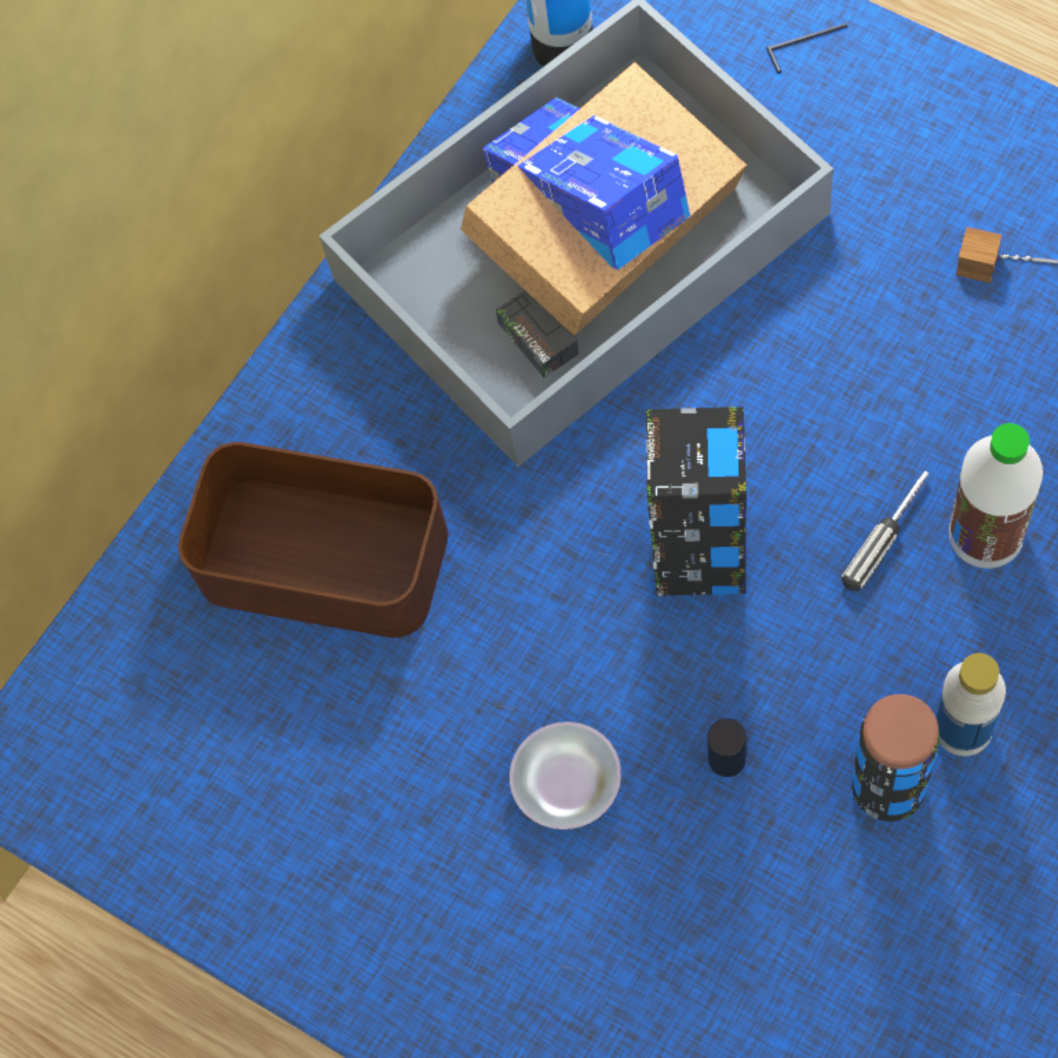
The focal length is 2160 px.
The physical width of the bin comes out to 0.14 metres.
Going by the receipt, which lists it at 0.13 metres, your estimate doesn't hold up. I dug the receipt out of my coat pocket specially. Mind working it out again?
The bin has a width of 0.13 metres.
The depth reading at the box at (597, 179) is 1.74 metres.
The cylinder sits 1.6 metres from the camera.
